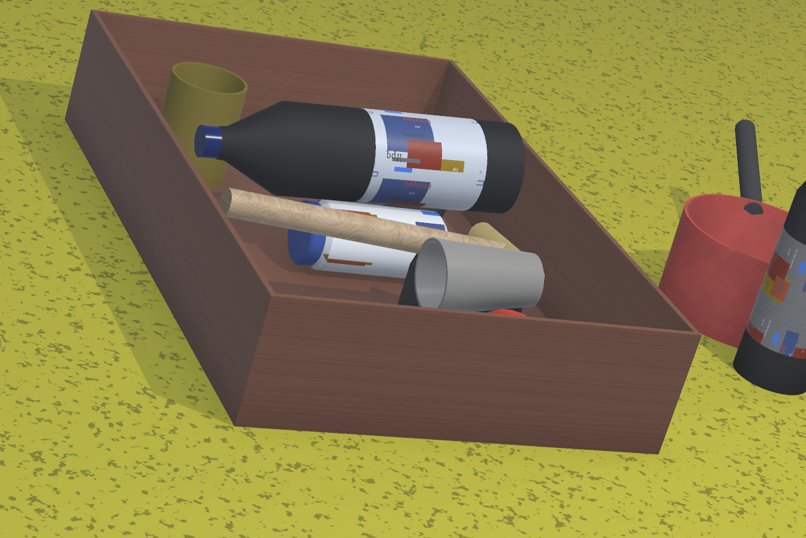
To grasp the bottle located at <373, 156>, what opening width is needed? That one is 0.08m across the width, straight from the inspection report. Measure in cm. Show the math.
Real size = 8.0 cm (your figure)
There's nothing to calculate: the width is 8.0 cm.
